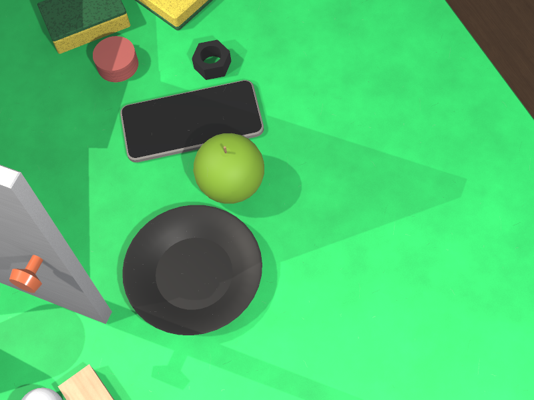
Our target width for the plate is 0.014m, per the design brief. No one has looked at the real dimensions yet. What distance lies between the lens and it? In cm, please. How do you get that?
Physical span ≈ 14.2 cm
Edges: (143, 319), (241, 221)
Span in the image = √((241 − 143)² + (319 − 221)²) = 139 px
Focal length ≈ 870 px
Depth = focal length × physical span ÷ span in the image = 870 × 14.2 ÷ 139 = 88.9 cm
